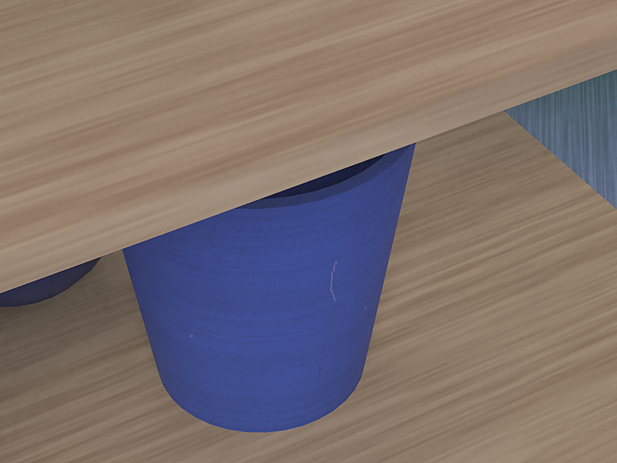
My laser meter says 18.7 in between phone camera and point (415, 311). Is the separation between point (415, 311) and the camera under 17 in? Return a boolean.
False
